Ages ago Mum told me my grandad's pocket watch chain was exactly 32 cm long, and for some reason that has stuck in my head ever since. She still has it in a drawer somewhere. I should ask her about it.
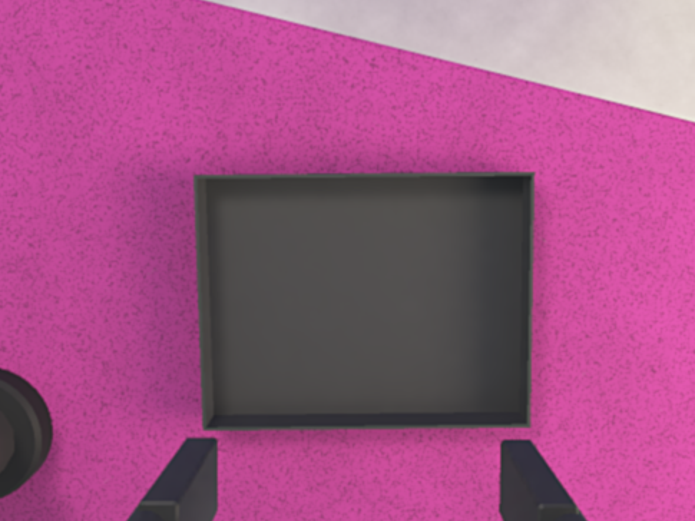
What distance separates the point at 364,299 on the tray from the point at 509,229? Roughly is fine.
Approximately 11 cm.
